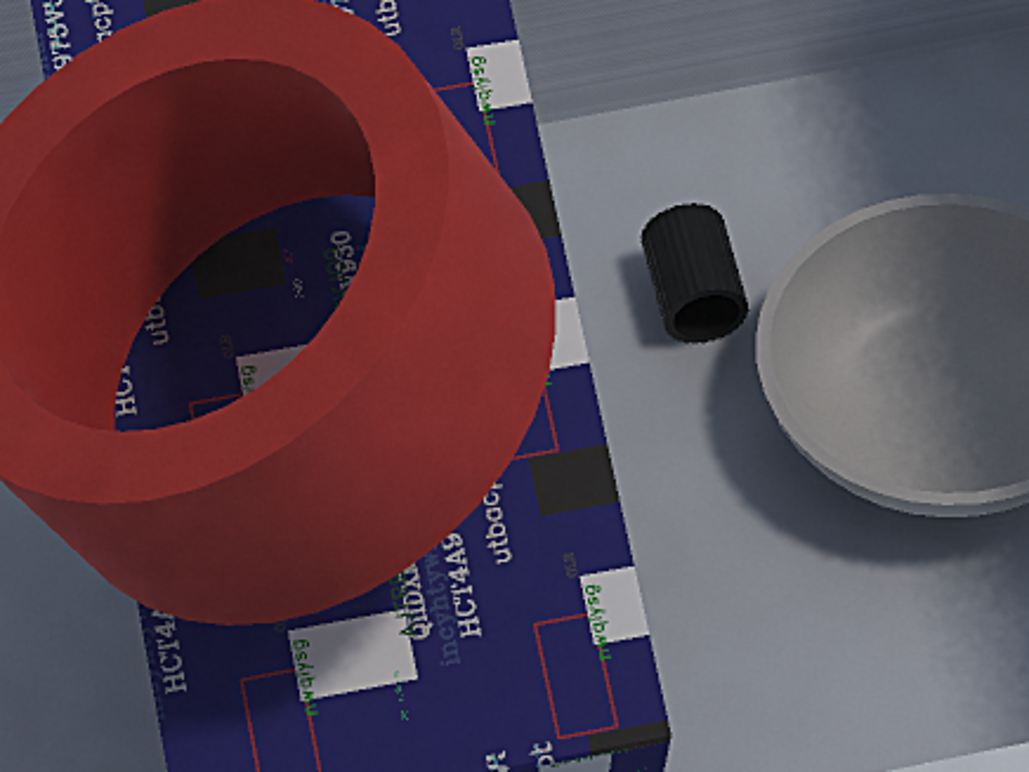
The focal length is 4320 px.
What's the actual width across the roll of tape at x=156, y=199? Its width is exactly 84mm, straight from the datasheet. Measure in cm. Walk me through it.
Real size = 8.4 cm (as stated)
There's nothing to calculate: the width is 8.4 cm.
